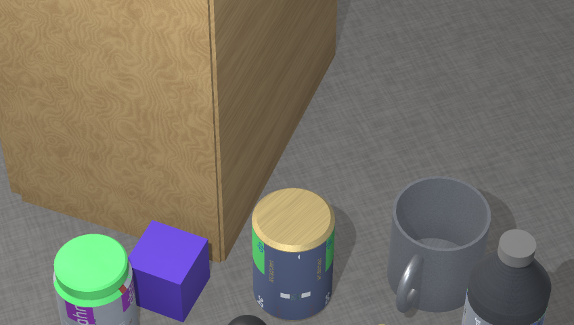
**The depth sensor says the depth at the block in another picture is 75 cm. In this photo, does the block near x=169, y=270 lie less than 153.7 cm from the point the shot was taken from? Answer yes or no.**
yes

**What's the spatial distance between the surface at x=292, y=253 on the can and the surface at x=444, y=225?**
19.2 cm

